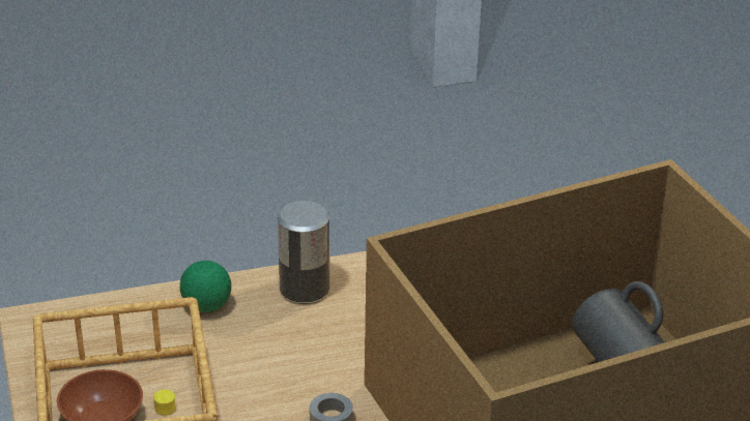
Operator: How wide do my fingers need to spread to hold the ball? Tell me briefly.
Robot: The ball has a width of 6 cm.
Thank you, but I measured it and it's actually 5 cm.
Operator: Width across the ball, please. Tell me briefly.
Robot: The physical width of the ball comes out to 5 cm.
